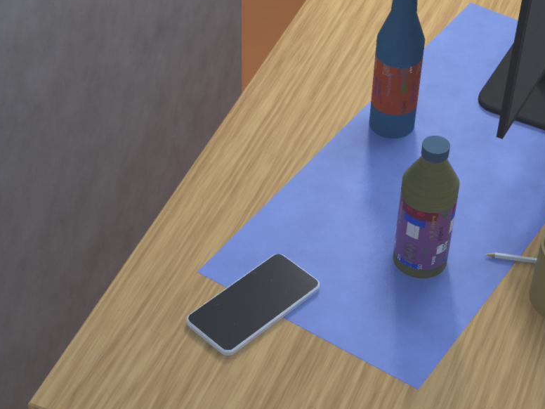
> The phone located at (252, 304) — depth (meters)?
1.38
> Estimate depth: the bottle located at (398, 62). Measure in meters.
1.52
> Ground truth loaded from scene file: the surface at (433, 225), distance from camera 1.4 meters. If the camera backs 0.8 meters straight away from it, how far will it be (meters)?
2.2
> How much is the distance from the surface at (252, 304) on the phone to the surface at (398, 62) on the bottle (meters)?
0.37
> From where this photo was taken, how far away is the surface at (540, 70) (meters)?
1.55
